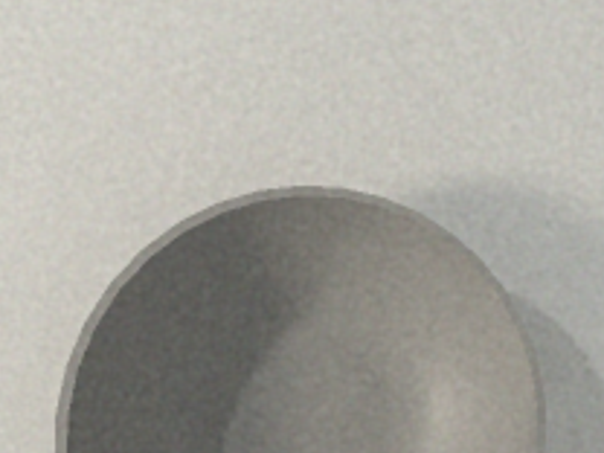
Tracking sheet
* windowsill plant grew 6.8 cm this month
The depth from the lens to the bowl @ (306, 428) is 28.6 cm.
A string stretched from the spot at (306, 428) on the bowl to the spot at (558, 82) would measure 16.1 cm.
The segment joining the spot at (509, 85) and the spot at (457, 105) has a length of 2.3 cm.
